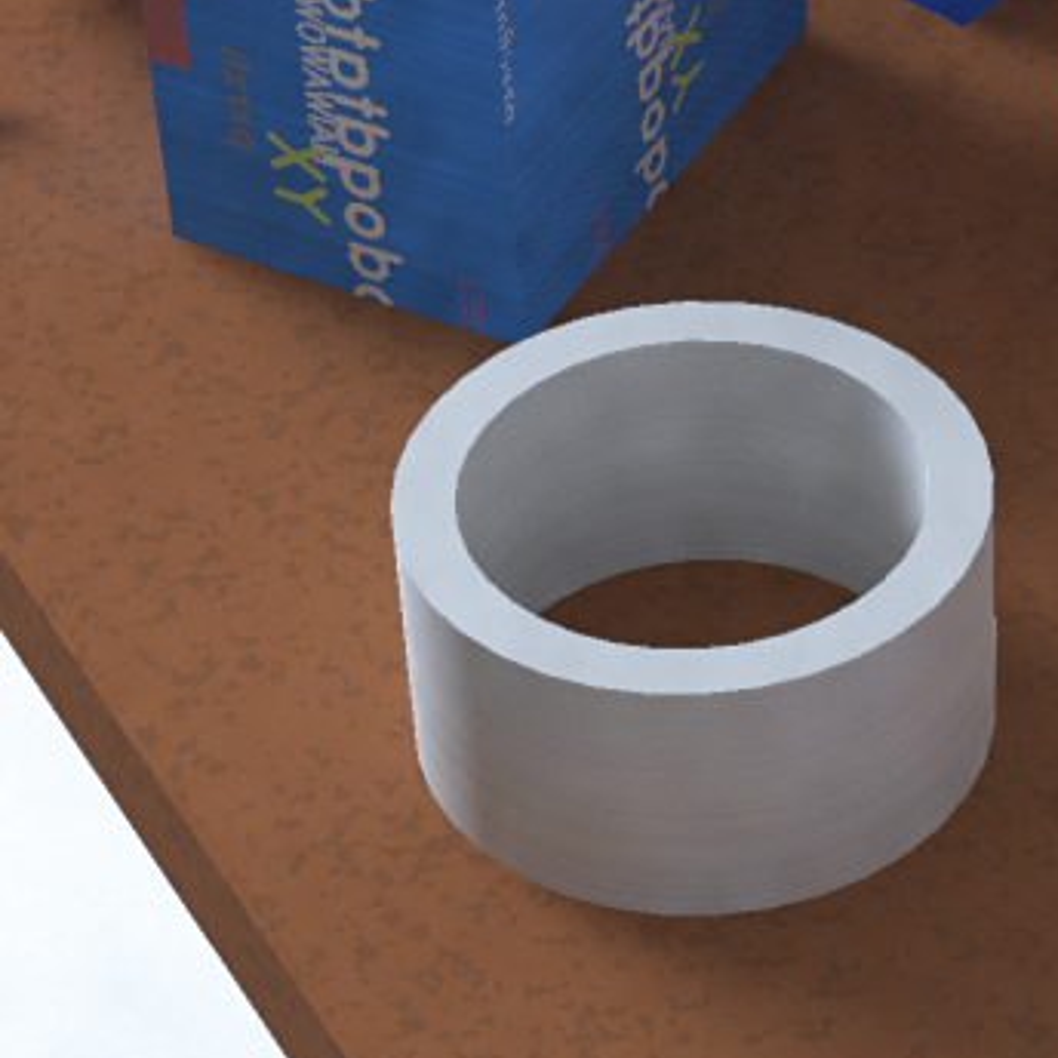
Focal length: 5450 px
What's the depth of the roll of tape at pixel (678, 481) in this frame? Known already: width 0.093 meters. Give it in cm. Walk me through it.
Actual size ~ 9.3 cm (your figure)
Opposite edges: (404, 607), (991, 607)
Size in the image = 991 - 404 = 587 px
Distance = focal length * actual size / size in the image = 5450 * 9.3 / 587 = 86.3 cm
